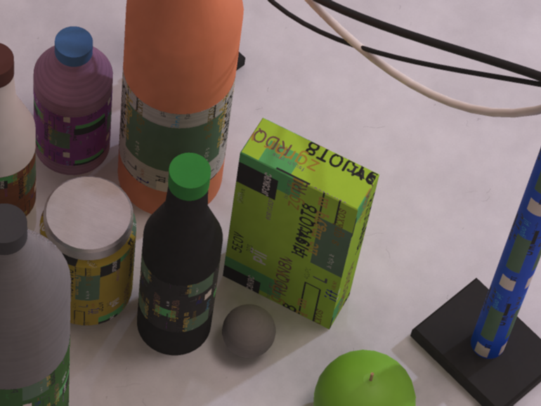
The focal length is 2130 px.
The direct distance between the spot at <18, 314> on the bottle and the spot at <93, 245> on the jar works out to 0.6 ft.
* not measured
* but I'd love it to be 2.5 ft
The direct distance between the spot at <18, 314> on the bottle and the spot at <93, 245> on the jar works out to 0.6 ft.
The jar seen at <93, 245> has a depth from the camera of 5.3 ft.
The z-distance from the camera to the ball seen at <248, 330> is 5.5 ft.
